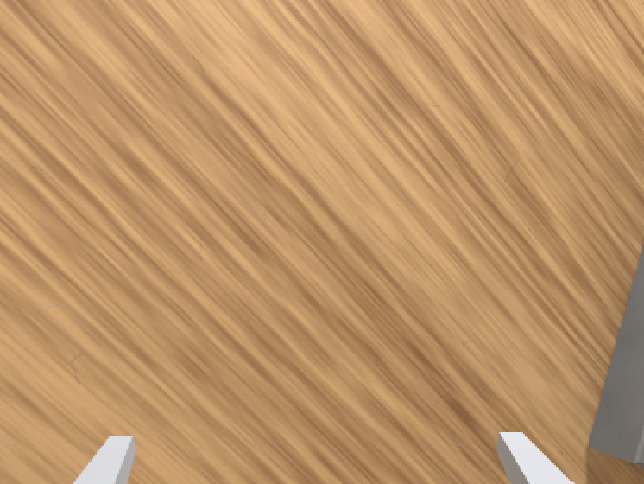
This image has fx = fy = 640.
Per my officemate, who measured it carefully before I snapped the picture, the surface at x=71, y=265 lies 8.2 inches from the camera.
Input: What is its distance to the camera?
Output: 8.2 inches.
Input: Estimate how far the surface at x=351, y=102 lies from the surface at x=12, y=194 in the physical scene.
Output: 4.9 inches.
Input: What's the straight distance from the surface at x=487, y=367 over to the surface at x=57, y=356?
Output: 6.6 inches.
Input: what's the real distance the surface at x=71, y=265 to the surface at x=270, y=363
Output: 3.1 inches.
